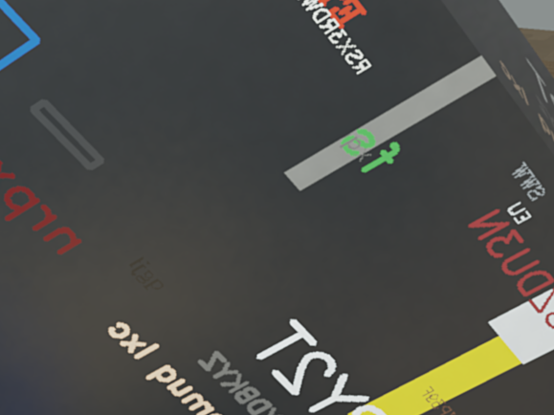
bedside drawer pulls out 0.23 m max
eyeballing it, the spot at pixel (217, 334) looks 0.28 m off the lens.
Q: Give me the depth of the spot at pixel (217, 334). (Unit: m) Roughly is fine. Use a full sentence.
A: The camera depth at the spot at pixel (217, 334) is 0.29 m.
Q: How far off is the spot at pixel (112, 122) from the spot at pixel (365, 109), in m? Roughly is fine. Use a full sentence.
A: The Euclidean distance from the spot at pixel (365, 109) to the spot at pixel (112, 122) measures 0.05 m.
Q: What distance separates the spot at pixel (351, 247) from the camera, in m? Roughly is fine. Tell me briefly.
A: The spot at pixel (351, 247) sits 0.27 m from the camera.
